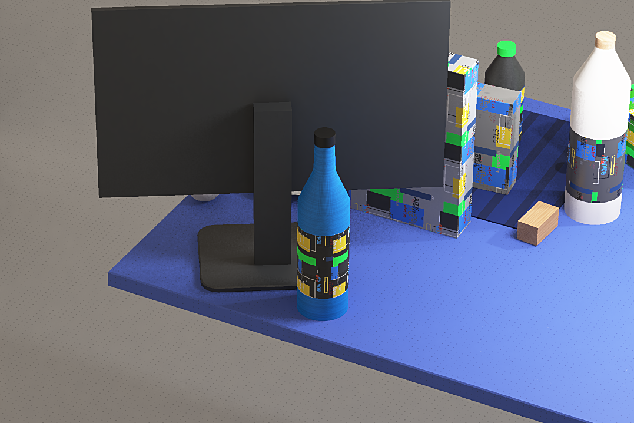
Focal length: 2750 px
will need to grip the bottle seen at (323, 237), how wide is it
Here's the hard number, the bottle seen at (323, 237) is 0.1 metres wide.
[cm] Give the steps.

True size ~ 10.0 cm, as given
Answer: 10.0 cm
